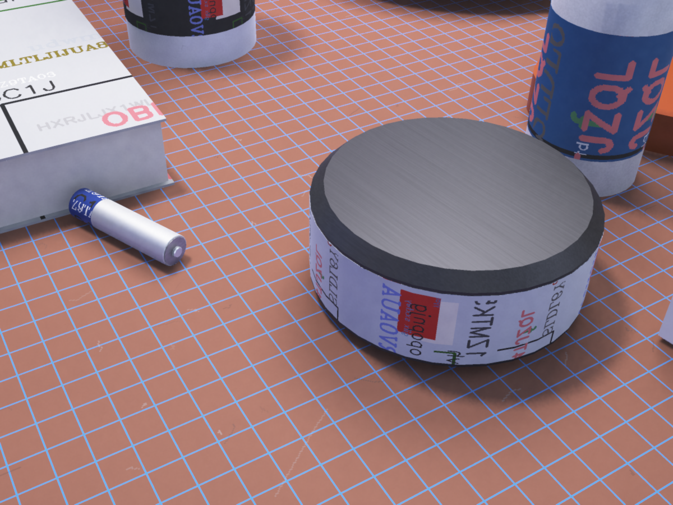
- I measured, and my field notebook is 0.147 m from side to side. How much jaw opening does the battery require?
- 0.01 m
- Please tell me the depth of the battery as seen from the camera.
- 0.255 m
